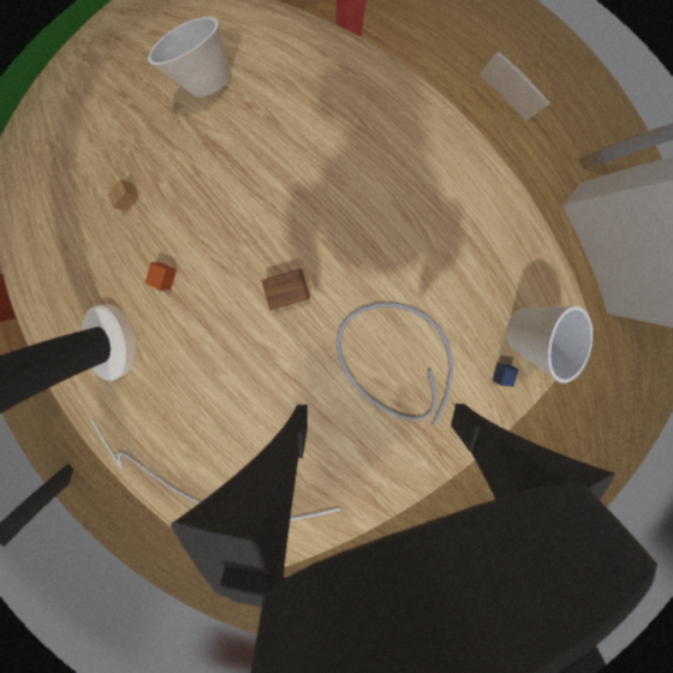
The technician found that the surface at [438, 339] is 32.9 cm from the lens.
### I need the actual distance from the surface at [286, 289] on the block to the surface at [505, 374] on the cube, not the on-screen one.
30.9 cm

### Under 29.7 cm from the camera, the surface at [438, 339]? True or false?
False

